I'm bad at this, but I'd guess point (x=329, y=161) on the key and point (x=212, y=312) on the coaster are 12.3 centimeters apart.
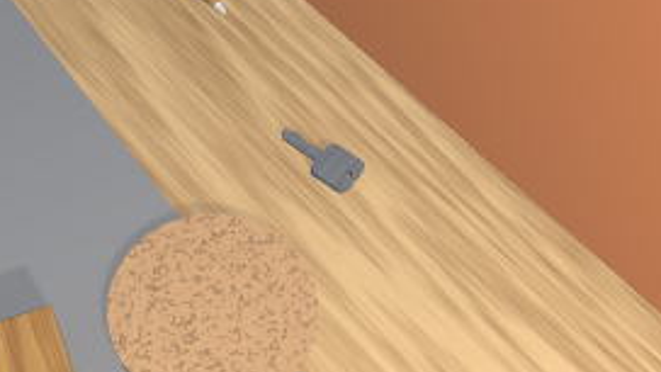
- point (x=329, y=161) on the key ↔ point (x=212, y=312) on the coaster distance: 10.9 centimeters
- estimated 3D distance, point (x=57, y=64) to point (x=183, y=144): 8.7 centimeters
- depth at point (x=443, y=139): 45.2 centimeters
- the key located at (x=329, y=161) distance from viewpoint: 42.7 centimeters
